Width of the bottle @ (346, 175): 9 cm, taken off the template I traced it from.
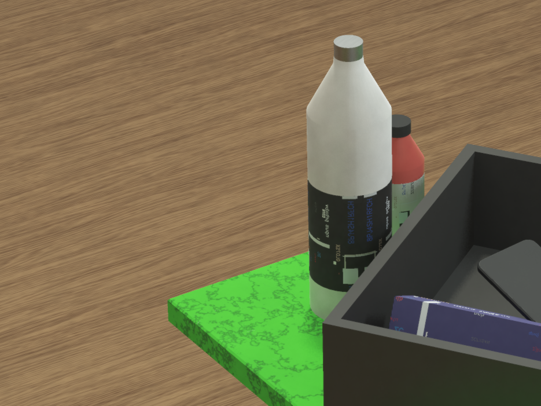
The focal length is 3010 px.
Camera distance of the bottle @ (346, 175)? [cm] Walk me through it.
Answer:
Real span ≈ 9.0 cm (given)
Edges: (307, 177), (391, 176)
Apparent span = √((391 - 307)² + (177 - 176)²) = 84 px
Depth = focal length · real span / apparent span = 3010 · 9.0 / 84 = 322.5 cm
